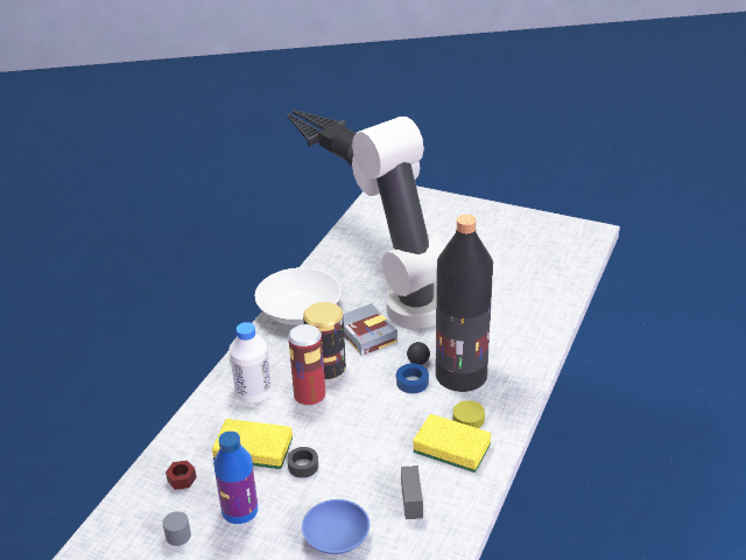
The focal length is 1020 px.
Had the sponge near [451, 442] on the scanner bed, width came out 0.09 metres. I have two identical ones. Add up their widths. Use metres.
0.18
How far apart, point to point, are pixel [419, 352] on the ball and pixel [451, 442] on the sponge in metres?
0.28
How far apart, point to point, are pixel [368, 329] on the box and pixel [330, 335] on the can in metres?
0.18
